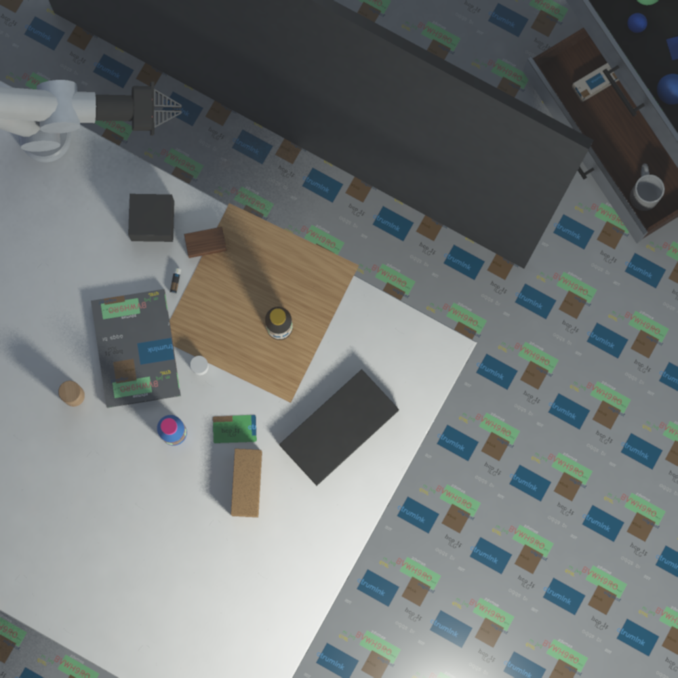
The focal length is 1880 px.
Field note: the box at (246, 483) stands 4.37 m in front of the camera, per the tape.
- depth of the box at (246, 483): 4.37 m
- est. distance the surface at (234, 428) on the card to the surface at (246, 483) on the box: 0.15 m
